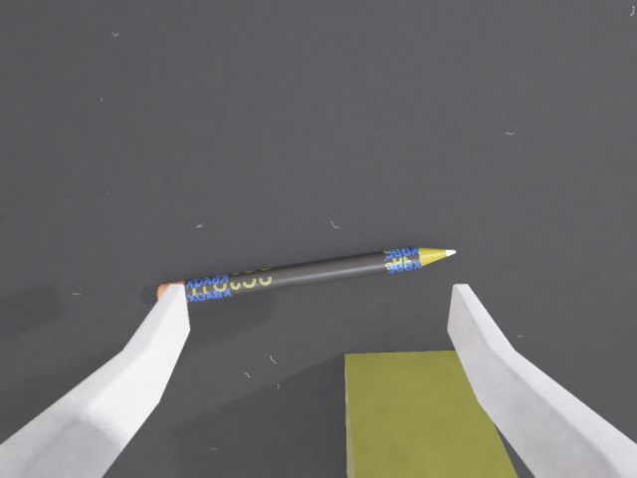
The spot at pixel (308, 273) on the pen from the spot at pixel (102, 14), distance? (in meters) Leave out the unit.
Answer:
0.105
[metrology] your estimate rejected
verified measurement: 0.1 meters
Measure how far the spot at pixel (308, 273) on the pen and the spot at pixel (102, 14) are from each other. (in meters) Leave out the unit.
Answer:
0.1
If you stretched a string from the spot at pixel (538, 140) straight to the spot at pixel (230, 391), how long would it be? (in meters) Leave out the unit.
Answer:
0.149
